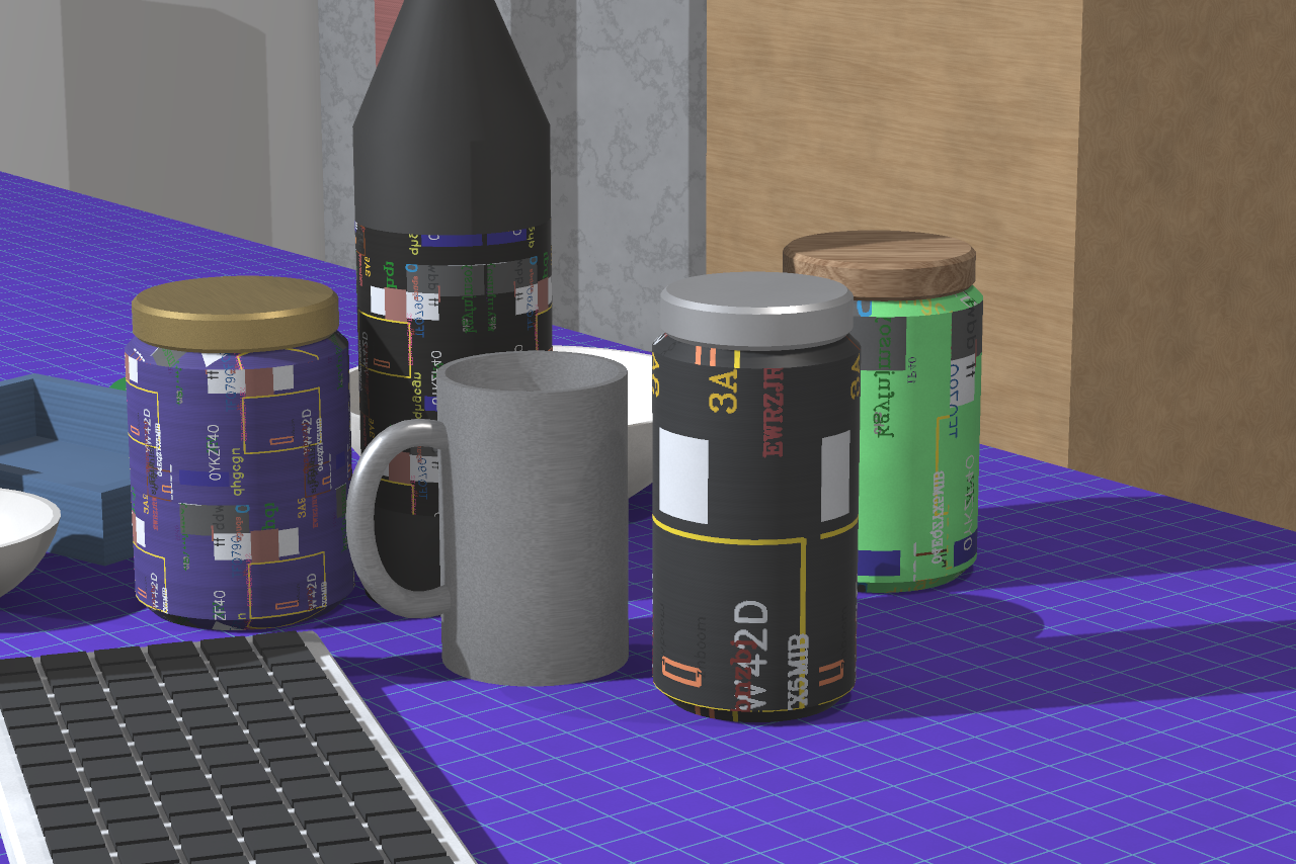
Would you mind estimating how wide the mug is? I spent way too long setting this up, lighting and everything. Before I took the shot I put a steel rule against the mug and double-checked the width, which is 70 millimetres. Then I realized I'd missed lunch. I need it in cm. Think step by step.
Real size = 7.0 cm (as stated)
Answer: 7.0 cm
